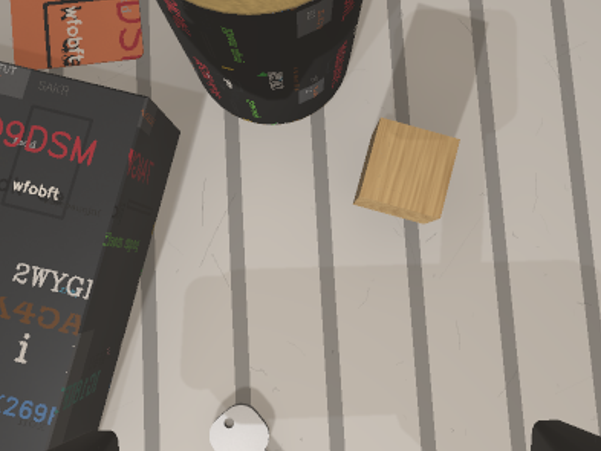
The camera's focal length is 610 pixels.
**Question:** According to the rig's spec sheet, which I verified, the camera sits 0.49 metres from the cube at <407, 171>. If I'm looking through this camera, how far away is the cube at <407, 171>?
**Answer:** 0.49 metres

